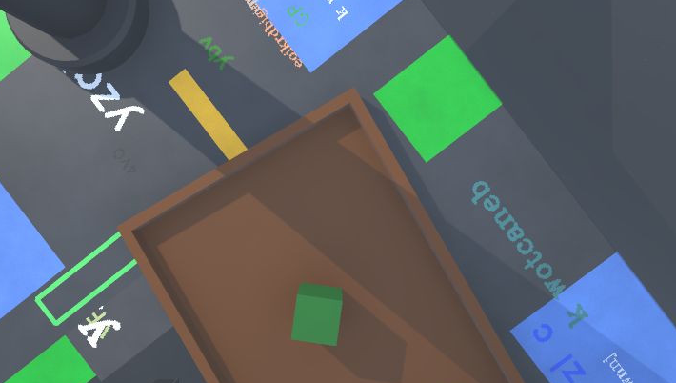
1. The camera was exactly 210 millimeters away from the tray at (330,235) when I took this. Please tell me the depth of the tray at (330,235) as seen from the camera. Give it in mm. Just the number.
210
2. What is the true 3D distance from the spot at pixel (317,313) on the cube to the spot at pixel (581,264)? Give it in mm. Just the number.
154
